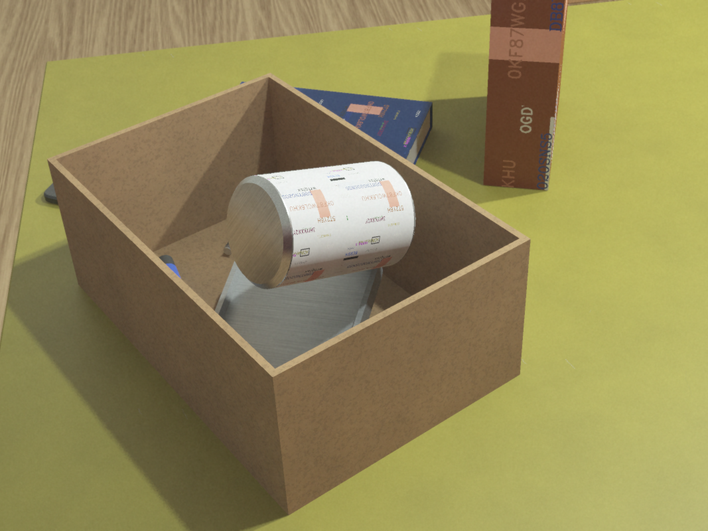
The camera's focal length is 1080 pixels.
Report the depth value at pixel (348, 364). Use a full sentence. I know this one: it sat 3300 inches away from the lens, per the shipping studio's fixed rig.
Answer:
Roughly 25.3 inches. The 3300 inches figure must have the wrong number or unit.
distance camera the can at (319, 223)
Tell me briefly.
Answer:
It's roughly 26.9 inches from the lens.
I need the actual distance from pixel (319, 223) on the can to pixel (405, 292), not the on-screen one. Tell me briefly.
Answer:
Straight line: 7 inches.
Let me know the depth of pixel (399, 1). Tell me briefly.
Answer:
Depth: 116.5 inches.
